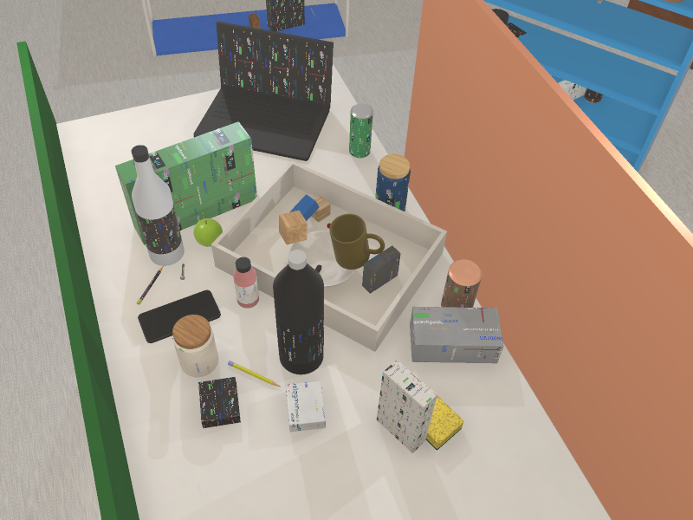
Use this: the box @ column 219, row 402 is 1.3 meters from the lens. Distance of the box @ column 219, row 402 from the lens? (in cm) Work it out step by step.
Distance = 130.0 cm, as given
No estimate is needed, so the answer is 130.0 cm.
